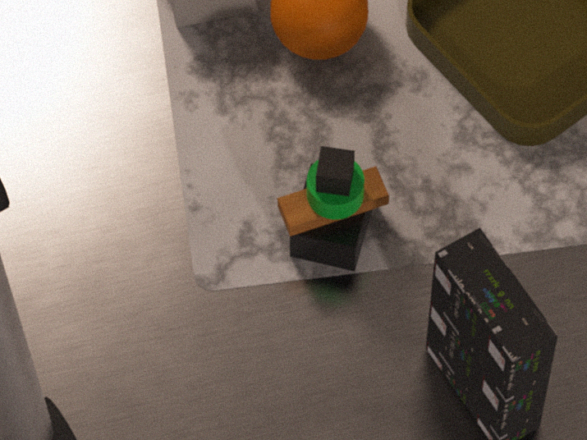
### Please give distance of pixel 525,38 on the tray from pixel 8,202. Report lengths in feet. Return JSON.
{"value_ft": 2.2}

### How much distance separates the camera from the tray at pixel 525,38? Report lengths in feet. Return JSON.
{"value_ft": 7.5}

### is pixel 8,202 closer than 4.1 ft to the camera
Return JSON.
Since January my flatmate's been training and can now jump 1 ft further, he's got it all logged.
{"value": false}

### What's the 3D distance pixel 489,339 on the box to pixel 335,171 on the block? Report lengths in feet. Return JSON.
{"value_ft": 0.7}

